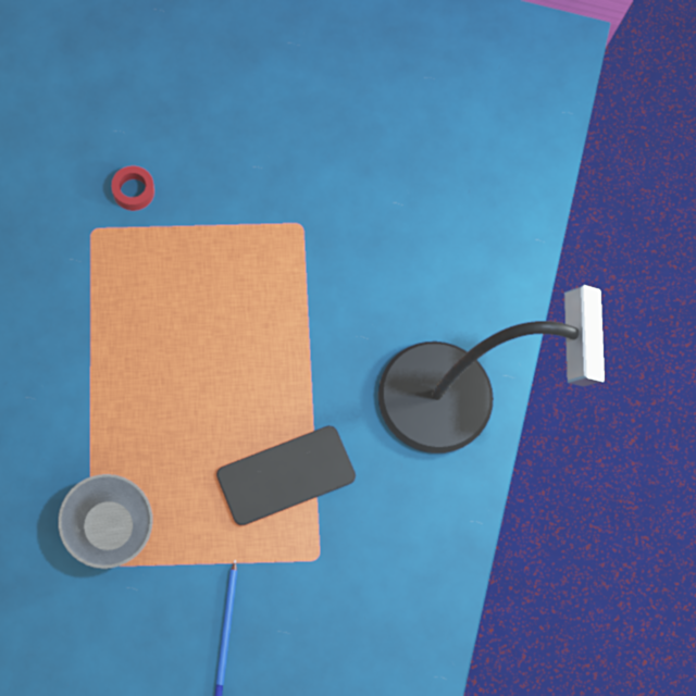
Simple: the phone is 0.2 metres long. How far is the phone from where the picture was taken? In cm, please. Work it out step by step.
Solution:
Actual size: about 20.0 cm (as stated)
Endpoints: (225, 499), (346, 451)
Size in pixels = sqrt((346 - 225)^2 + (499 - 451)^2) = 130 px
Focal length: about 1260 px
Distance = focal length * actual size / size in pixels = 1260 * 20.0 / 130 = 193.8 cm
